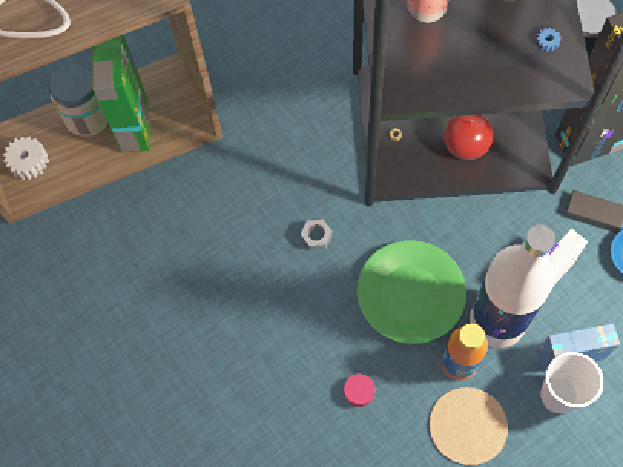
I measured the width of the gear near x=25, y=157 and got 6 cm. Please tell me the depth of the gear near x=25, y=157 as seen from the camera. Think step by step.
Physical span = 6.0 cm (as stated)
Edge pixels: (7, 166), (44, 148)
Span in pixels = sqrt((44 - 7)**2 + (166 - 148)**2) = 41 px
Focal length ~ 940 px
Distance = focal length * physical span / span in pixels = 940 * 6.0 / 41 = 137.6 cm
